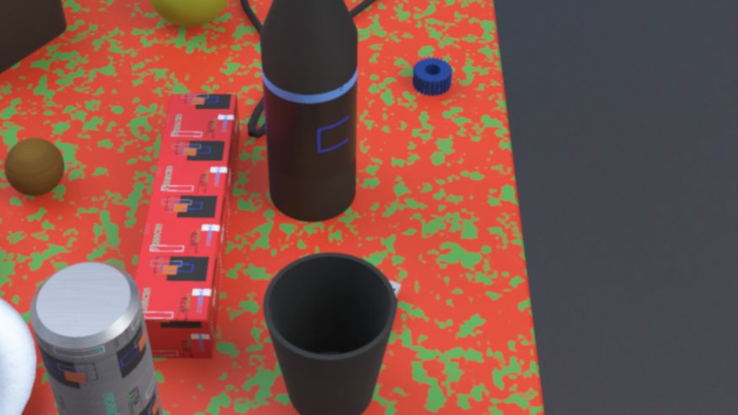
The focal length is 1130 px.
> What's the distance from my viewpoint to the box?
70.6 cm
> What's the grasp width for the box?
5.2 cm
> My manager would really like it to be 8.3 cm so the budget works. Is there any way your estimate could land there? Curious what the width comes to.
5.2 cm
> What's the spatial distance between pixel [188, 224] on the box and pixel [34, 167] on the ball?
12.3 cm
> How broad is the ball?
3.9 cm
